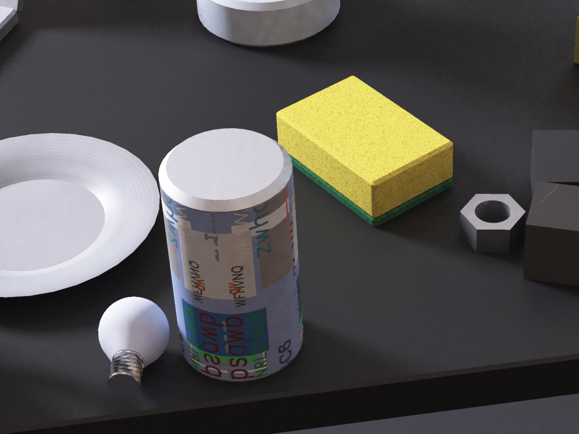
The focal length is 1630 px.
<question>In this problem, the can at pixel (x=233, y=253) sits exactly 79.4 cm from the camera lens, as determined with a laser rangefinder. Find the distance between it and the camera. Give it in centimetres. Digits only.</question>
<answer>79.4</answer>
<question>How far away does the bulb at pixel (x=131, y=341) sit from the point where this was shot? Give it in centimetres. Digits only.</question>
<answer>84.1</answer>
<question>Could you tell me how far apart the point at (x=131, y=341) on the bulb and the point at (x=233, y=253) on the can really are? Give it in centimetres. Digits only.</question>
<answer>8.5</answer>
